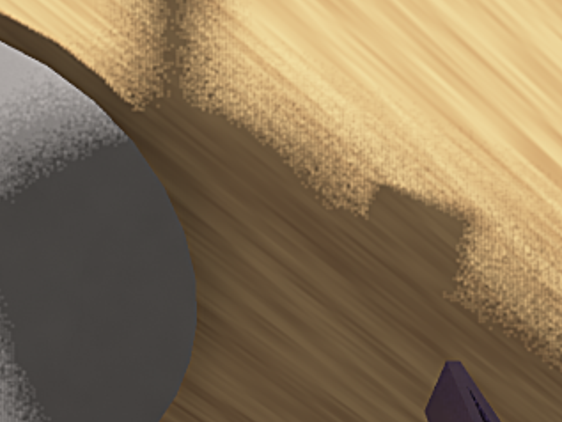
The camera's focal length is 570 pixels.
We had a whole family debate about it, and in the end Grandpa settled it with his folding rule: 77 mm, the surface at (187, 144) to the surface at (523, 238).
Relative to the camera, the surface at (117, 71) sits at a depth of 114 mm.
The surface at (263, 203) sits 129 mm from the camera.
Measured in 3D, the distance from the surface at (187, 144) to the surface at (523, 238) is 77 mm.
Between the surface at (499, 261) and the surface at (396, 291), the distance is 23 mm.
